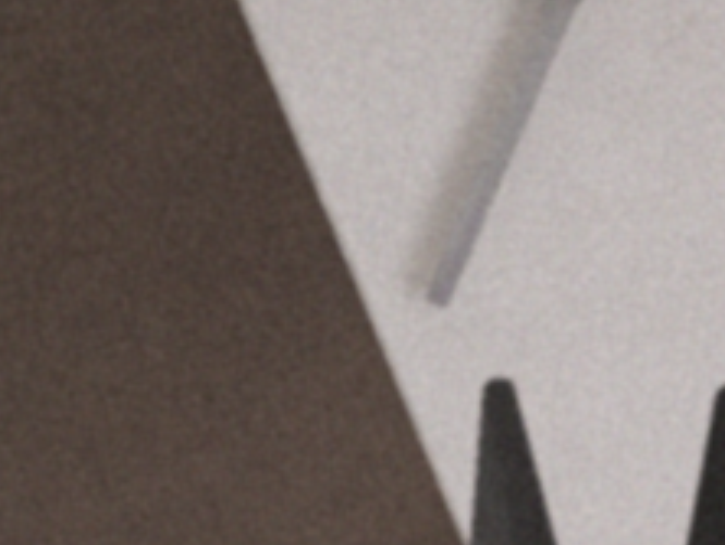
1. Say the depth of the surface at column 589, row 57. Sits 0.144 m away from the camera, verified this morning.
0.144 m
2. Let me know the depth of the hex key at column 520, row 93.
0.143 m
